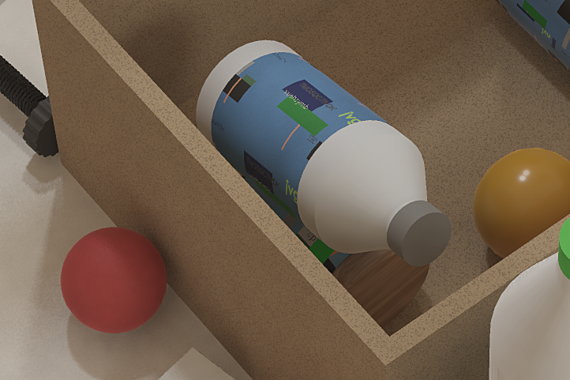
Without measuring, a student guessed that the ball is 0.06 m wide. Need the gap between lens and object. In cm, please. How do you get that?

True size ~ 5.6 cm
Endpoints: (76, 243), (151, 317)
Size in pixels = sqrt((151 - 76)**2 + (317 - 243)**2) = 105 px
Focal length ~ 3090 px
Depth = focal length * true size / size in pixels = 3090 * 5.6 / 105 = 164.8 cm
